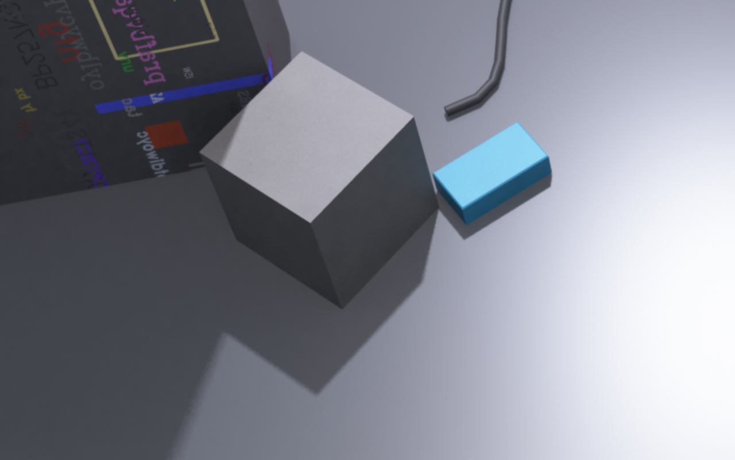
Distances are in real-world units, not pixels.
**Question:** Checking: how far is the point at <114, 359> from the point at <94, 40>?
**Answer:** Somewhere around 107 mm.

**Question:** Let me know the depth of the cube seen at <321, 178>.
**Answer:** It's about 671 mm away.

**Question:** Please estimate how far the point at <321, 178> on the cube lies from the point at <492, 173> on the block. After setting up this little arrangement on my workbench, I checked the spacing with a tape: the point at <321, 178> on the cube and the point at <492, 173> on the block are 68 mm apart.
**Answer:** 68 mm

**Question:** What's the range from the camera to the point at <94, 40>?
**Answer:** 685 mm from the camera.

